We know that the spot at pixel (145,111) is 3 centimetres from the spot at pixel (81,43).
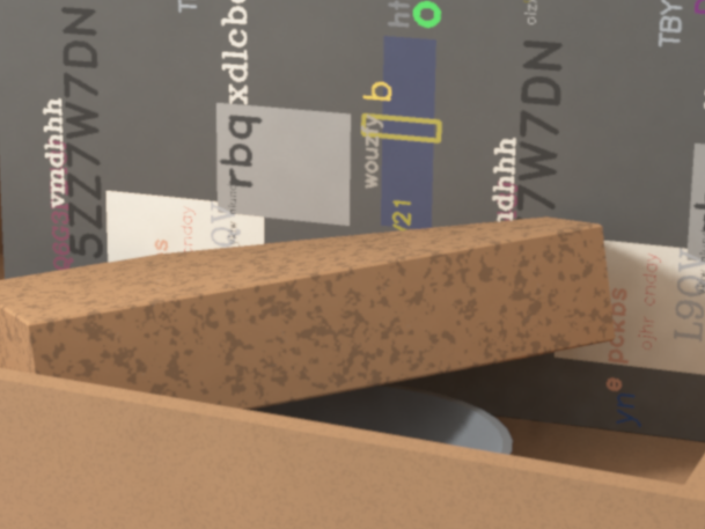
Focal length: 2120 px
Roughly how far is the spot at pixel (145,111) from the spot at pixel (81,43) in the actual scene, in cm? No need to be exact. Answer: 3 centimetres
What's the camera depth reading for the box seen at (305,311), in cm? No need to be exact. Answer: 59 centimetres
